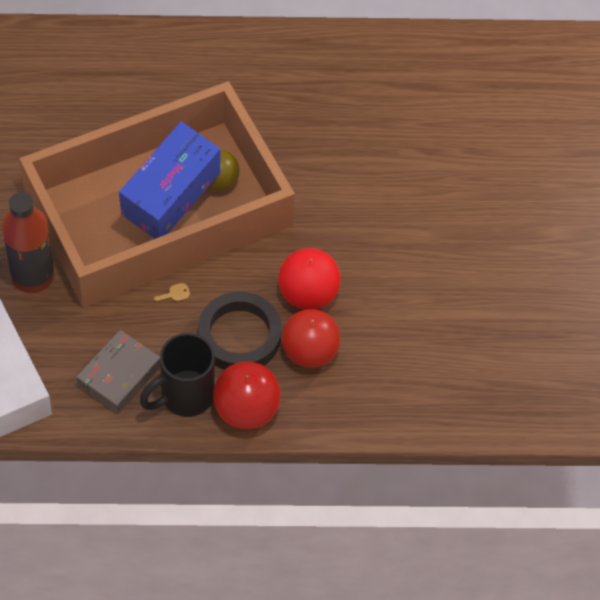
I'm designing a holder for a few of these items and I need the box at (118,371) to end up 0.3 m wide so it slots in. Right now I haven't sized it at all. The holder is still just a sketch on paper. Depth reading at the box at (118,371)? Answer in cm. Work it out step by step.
True span ≈ 9.0 cm
Opposite edges: (95, 397), (142, 345)
Span in the image = √((142 - 95)² + (397 - 345)²) = 70 px
Focal length ≈ 1840 px
Depth = focal length · true span / span in the image = 1840 · 9.0 / 70 = 236.6 cm
